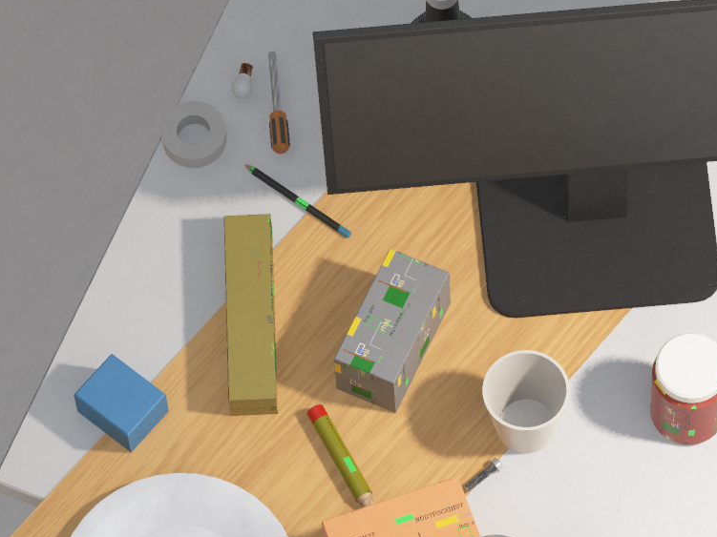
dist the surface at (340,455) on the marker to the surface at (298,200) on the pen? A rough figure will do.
~0.3 metres.
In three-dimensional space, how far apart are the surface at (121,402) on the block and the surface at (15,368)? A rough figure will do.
~0.8 metres.
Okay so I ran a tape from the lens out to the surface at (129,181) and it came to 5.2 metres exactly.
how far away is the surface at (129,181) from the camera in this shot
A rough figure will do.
5.2 metres.
